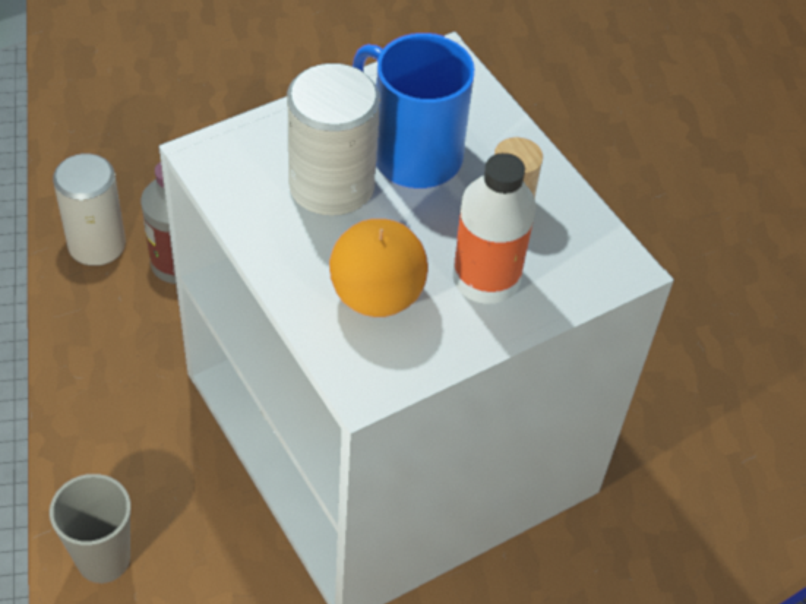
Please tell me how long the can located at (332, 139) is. 125 mm
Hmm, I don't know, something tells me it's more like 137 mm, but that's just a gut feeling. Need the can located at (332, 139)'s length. 125 mm
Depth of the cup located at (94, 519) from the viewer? 1361 mm
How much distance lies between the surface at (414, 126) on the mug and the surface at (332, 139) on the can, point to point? 79 mm
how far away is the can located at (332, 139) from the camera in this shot 1090 mm
